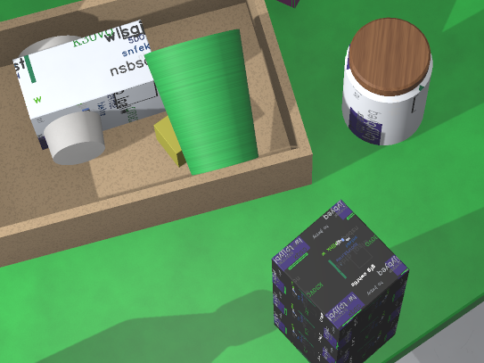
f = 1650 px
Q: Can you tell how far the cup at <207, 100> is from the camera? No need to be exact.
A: 139 centimeters.
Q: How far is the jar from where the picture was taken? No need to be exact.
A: 138 centimeters.
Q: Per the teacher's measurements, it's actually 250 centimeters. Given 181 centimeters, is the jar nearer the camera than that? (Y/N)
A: N.
